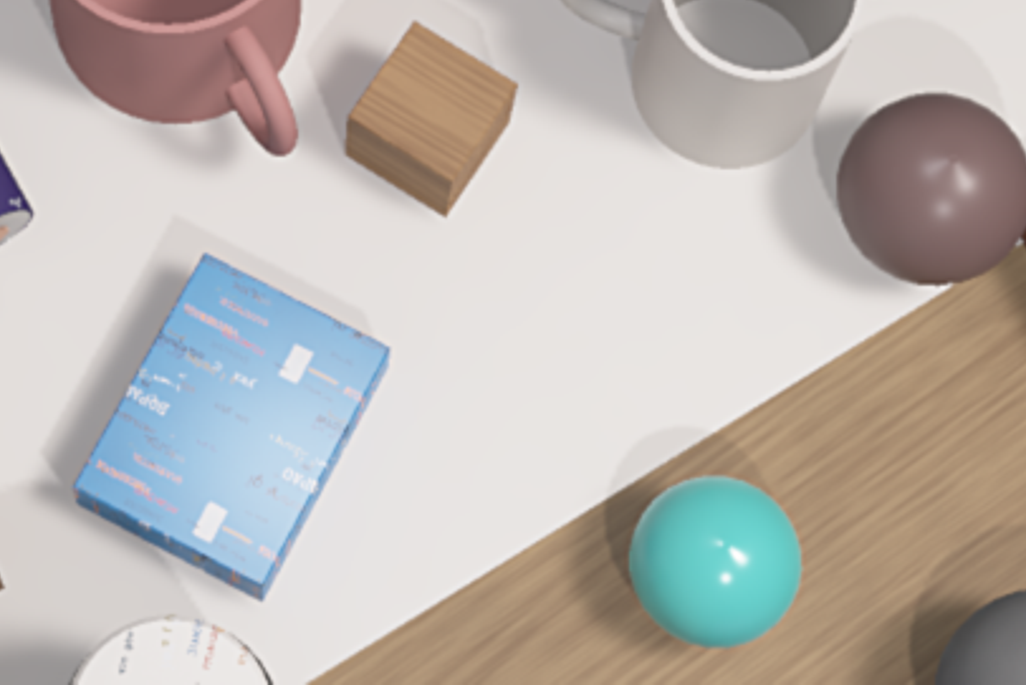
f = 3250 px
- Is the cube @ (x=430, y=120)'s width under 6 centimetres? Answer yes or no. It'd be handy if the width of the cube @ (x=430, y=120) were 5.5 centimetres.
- Yes.
